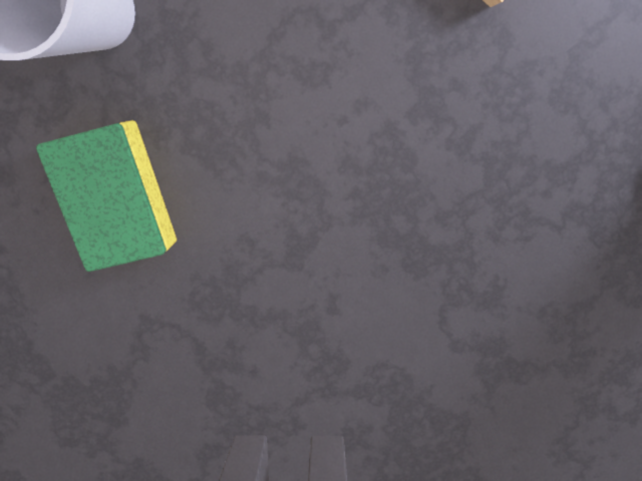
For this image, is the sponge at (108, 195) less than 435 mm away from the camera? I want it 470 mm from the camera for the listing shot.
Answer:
Yes.
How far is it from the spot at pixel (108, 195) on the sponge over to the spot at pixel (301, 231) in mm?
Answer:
135 mm.
